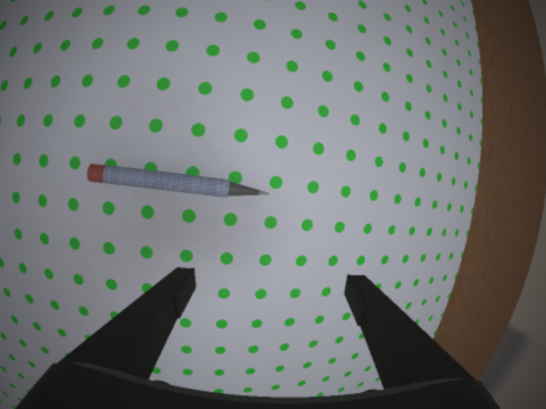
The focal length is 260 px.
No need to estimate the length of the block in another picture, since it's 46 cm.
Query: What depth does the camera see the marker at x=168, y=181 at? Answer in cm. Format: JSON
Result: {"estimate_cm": 17.1}
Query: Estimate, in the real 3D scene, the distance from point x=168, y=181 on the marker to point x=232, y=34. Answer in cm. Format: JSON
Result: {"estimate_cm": 12.8}
